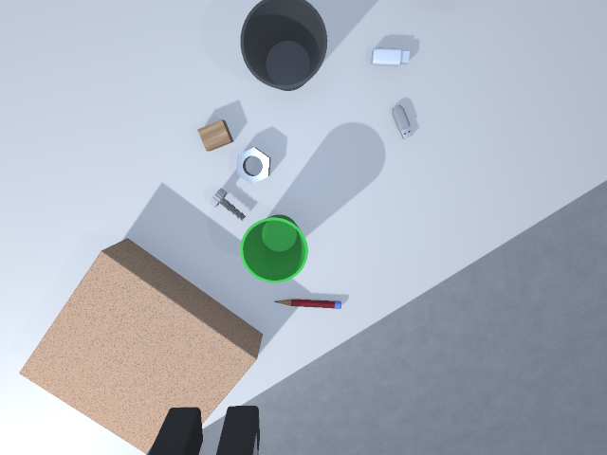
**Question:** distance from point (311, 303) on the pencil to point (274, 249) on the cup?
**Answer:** About 3.5 inches.

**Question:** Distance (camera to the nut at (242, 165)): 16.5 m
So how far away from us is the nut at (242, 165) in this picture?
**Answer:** I think there's been a mix-up: it looks like 16.5 inches, not 16.5 m.

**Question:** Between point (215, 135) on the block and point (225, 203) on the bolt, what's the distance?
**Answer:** ~3.3 inches

